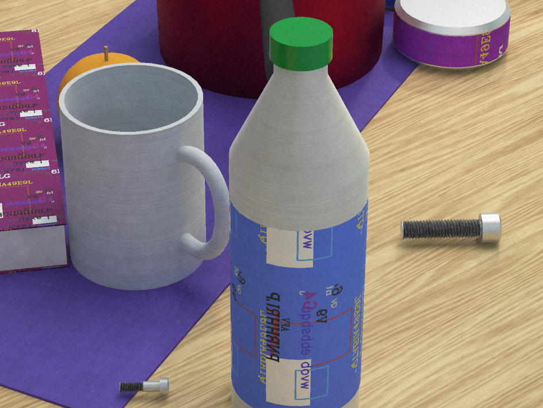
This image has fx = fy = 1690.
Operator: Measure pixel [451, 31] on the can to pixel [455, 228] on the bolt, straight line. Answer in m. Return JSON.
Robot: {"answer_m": 0.217}
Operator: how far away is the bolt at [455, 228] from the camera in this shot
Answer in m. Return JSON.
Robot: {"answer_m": 1.036}
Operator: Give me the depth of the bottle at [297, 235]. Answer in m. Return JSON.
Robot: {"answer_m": 0.819}
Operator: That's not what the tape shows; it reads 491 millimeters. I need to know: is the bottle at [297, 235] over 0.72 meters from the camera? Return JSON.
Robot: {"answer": false}
